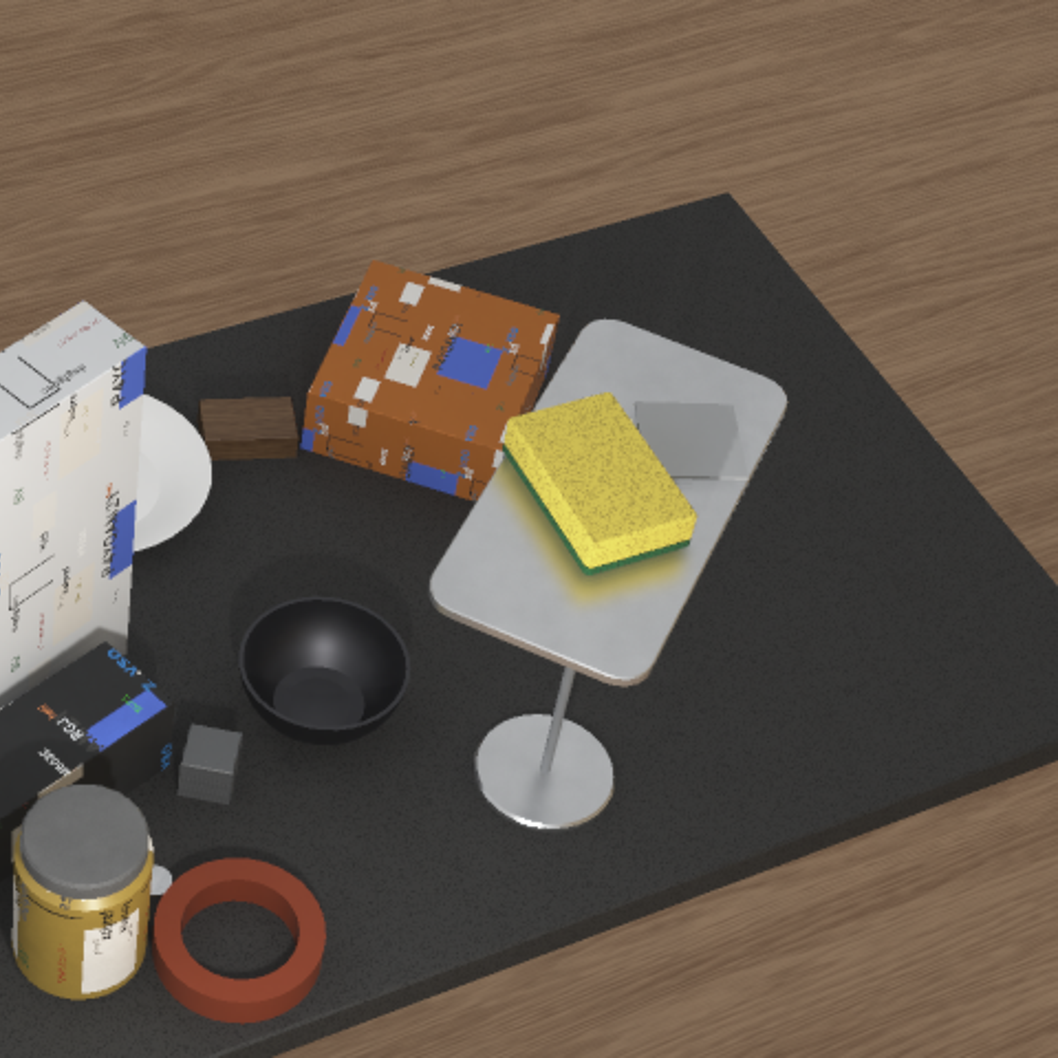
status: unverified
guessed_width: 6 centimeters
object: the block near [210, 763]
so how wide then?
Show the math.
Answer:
Depth ≈ 184.8 cm
Endpoints: (181, 759), (236, 769)
Size in pixels = √((236 - 181)² + (769 - 759)²) = 56 px
Focal length ≈ 2790 px
Actual size = depth × size in pixels / focal length = 184.8 × 56 / 2790 = 3.7 cm
